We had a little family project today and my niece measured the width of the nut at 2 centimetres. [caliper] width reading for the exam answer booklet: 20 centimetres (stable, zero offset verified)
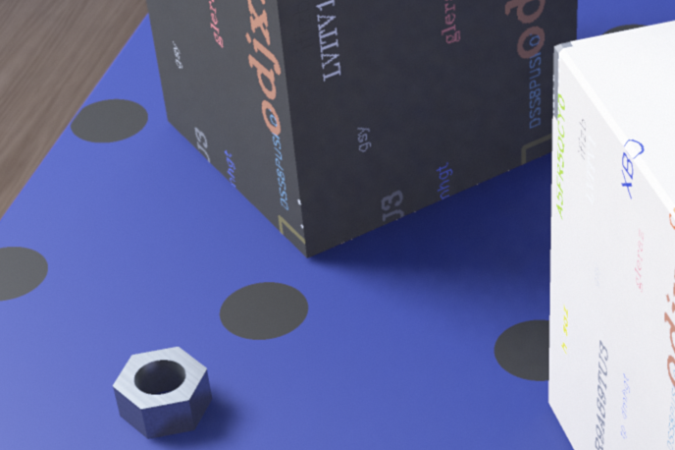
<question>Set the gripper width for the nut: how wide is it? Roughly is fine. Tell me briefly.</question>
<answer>2 centimetres, as you mentioned.</answer>
